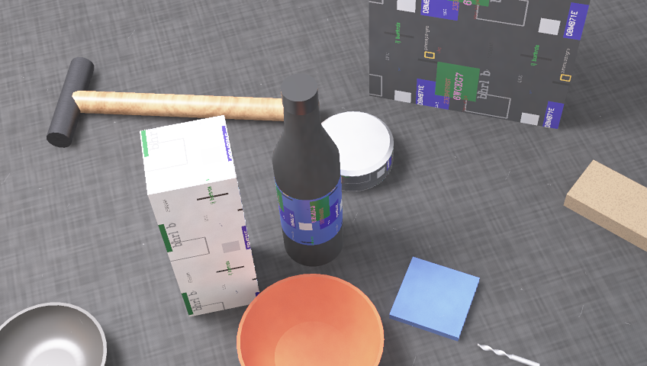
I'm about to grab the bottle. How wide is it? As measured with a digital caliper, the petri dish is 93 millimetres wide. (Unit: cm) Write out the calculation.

Distance from the camera ≈ 82.0 cm
Opposite edges: (274, 171), (340, 168)
Size in the image = √((340 - 274)² + (171 - 168)²) = 66 px
Focal length ≈ 940 px
True size = distance from the camera × size in the image / focal length = 82.0 × 66 / 940 = 5.8 cm
